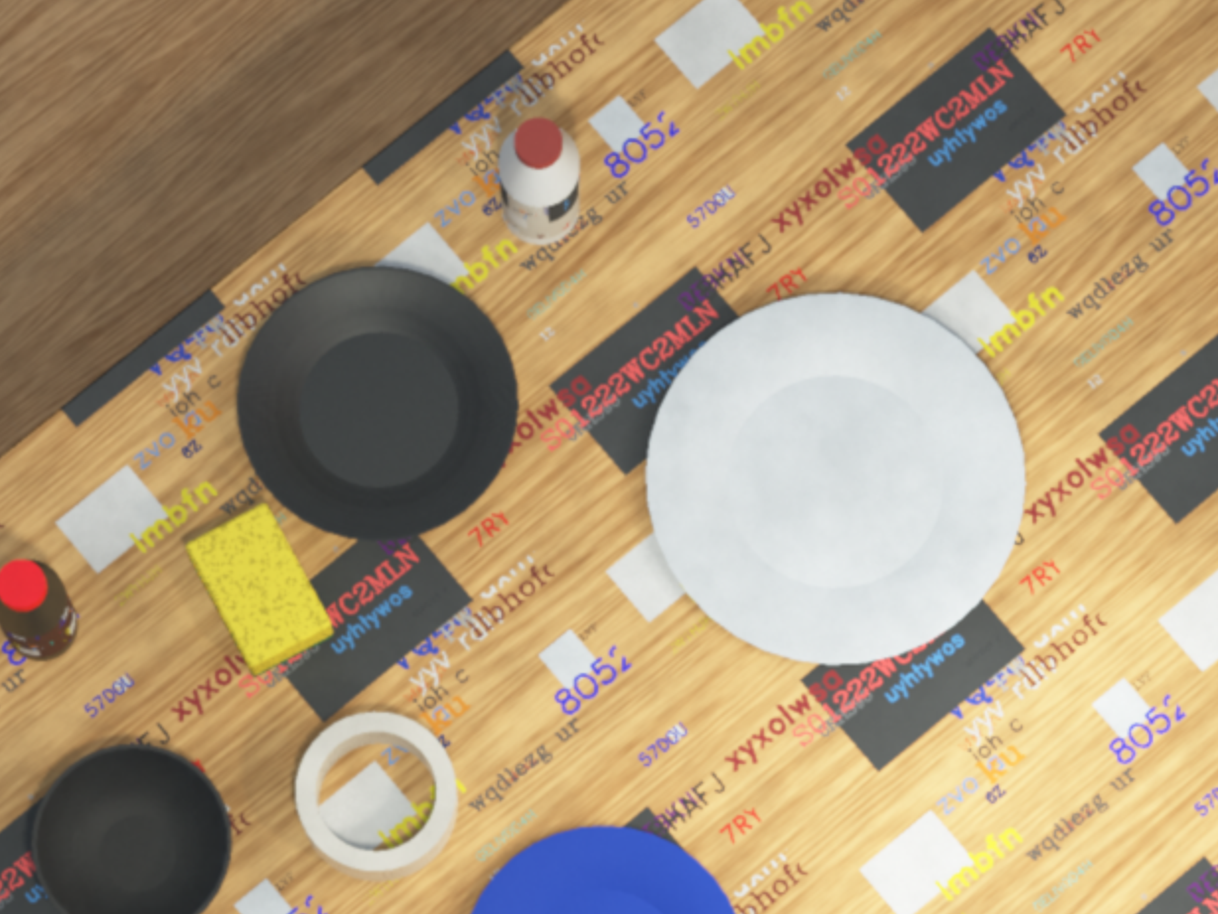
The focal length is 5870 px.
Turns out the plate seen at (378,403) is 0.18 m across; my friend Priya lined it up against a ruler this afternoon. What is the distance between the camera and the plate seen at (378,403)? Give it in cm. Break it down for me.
True size ≈ 18.0 cm (your figure)
Opposite edges: (237, 403), (518, 403)
Size in the image = 518 − 237 = 281 px
Depth = focal length × true size ÷ size in the image = 5870 × 18.0 ÷ 281 = 376.0 cm
